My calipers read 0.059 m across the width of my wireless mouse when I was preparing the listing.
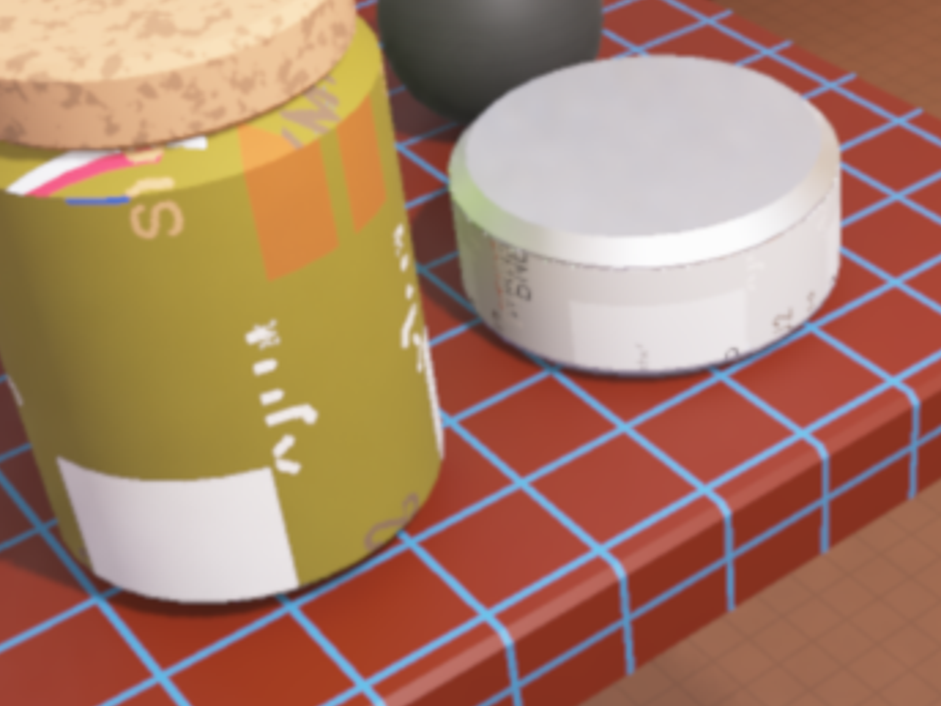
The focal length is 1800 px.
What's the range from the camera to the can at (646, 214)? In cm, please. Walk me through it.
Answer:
Real size ≈ 8.1 cm
Endpoints: (455, 217), (838, 217)
Size in pixels = 838 - 455 = 383 px
Distance = focal length * real size / size in pixels = 1800 * 8.1 / 383 = 38.1 cm
